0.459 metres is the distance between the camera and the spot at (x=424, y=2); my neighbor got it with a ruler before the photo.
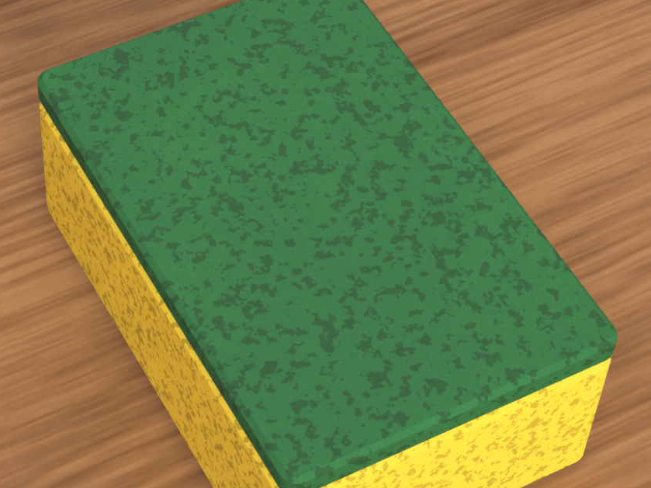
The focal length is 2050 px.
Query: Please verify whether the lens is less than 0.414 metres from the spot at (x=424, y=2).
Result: No
